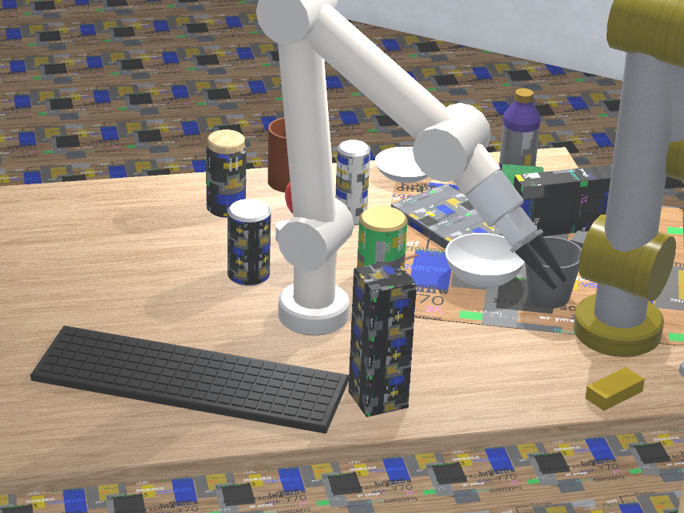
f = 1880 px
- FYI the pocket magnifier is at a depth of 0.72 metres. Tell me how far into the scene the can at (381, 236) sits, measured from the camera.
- 2.86 metres
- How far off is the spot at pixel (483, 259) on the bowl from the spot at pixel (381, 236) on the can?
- 0.21 metres
